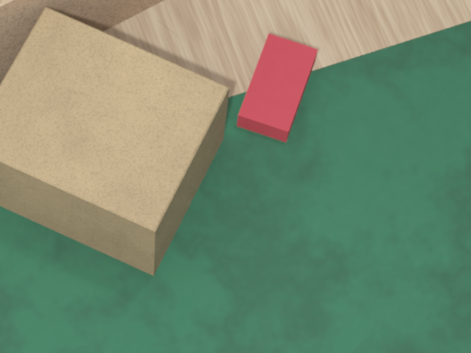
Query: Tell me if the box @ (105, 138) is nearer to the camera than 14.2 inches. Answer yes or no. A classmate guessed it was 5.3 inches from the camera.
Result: no
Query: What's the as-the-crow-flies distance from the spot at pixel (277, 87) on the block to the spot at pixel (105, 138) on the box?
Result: around 4.2 inches
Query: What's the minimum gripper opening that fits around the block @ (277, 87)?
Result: around 1 inch
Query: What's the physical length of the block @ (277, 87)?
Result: around 2 inches
